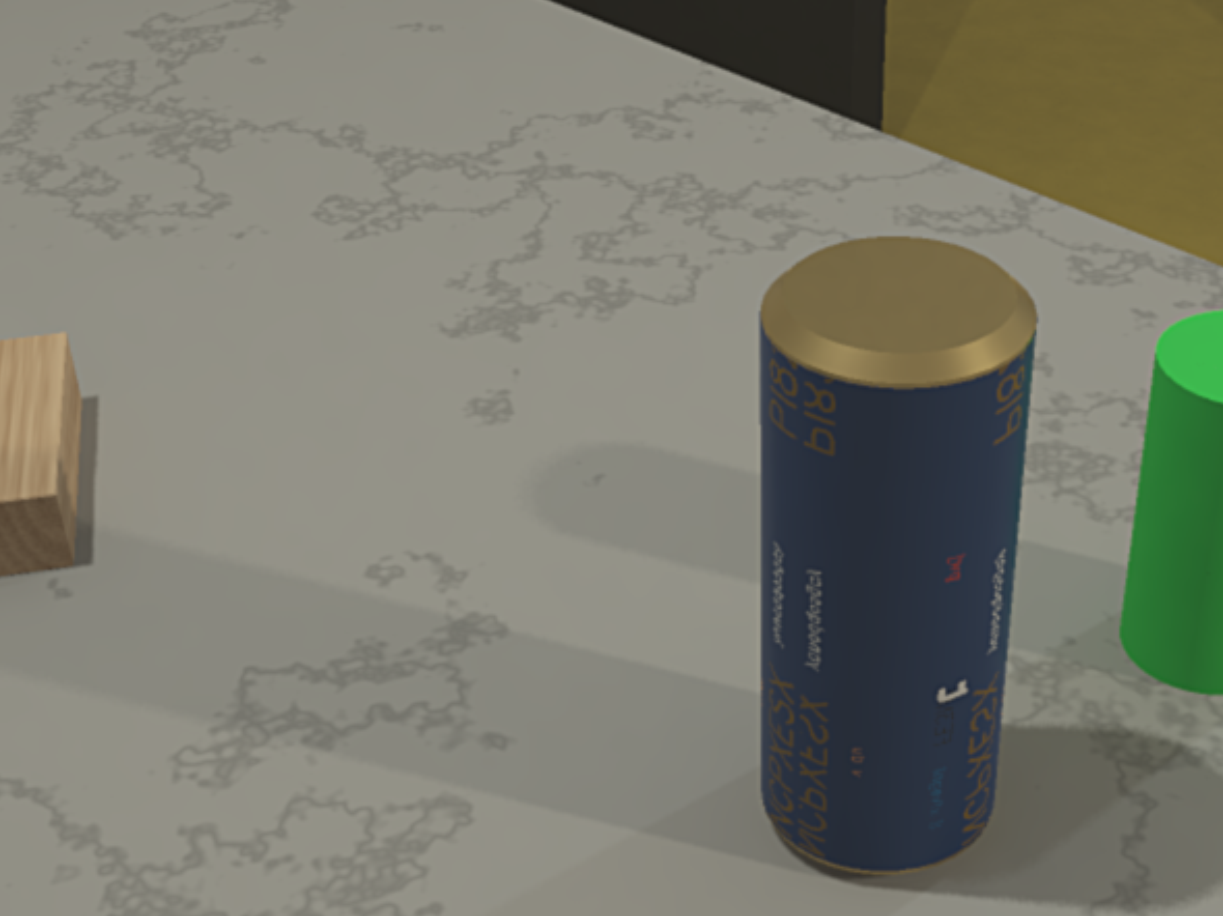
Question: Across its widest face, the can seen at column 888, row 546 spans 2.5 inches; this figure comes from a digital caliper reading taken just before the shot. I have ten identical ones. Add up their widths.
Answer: Going by the figure you gave, it's 25 inches.

